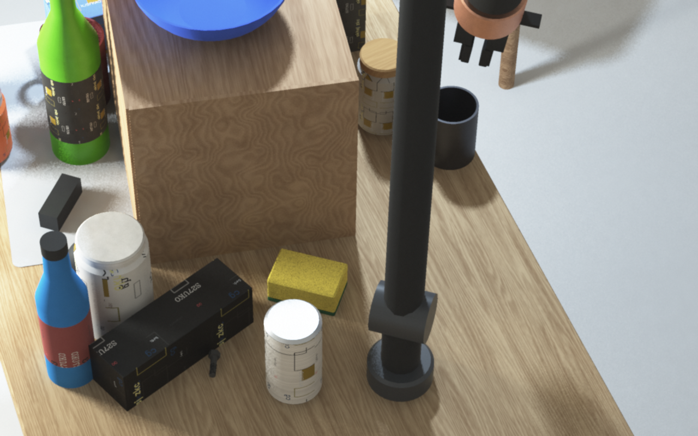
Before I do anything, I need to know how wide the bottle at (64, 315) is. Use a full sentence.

Edge to edge, the bottle at (64, 315) spans 0.06 metres.

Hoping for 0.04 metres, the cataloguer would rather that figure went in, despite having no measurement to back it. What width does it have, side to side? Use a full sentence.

Edge to edge, the bottle at (64, 315) spans 0.06 metres.

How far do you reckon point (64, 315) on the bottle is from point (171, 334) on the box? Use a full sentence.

Between point (64, 315) on the bottle and point (171, 334) on the box, the distance is 0.14 metres.

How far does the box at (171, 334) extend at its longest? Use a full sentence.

The overall length of the box at (171, 334) works out to 0.21 metres.

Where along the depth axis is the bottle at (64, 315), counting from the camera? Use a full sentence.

Seen from the camera, the bottle at (64, 315) lies at a depth of 2.24 metres.

